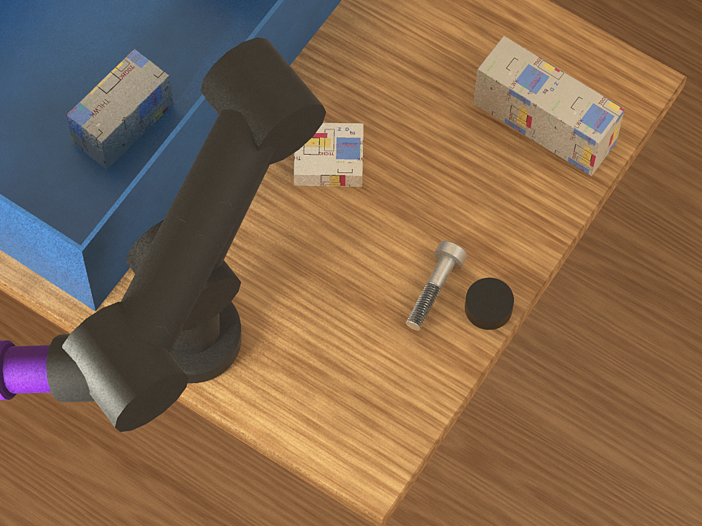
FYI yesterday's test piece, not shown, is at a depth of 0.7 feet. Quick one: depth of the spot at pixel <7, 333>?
Depth: 12 feet.
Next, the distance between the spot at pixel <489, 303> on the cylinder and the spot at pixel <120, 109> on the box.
Around 1.7 feet, point to point.
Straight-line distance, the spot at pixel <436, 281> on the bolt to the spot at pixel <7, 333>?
That's roughly 3.6 feet.
